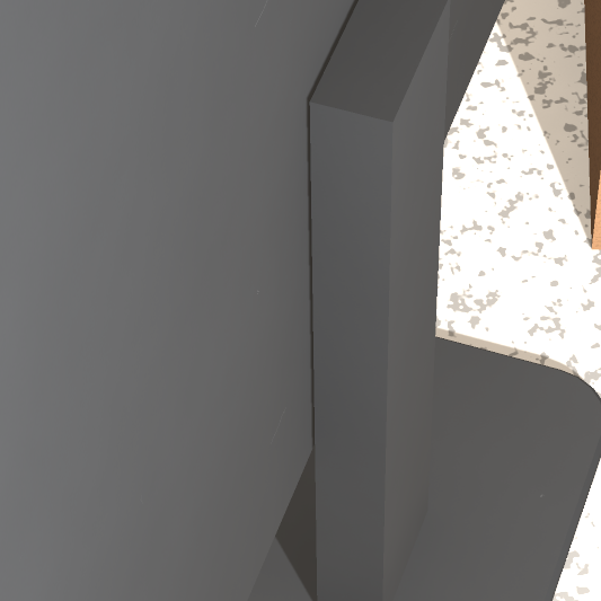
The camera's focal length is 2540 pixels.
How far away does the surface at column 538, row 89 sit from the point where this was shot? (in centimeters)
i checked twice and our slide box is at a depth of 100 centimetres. 111.4 centimetres
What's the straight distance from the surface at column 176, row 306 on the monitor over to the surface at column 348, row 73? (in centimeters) 11.5 centimetres
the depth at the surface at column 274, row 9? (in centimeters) 66.9 centimetres
